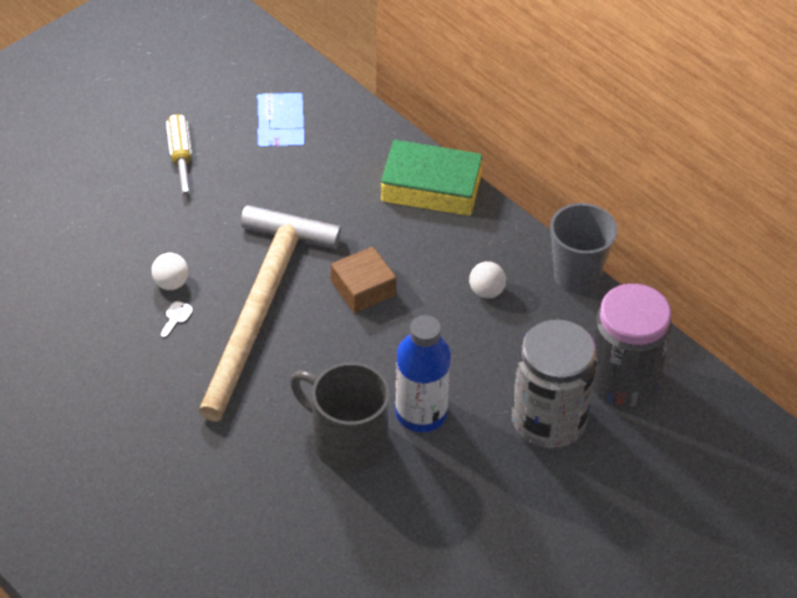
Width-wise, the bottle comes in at 0.05 meters.
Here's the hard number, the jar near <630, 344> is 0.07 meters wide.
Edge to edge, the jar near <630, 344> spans 0.07 meters.
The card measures 0.05 meters across.
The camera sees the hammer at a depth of 1.93 meters.
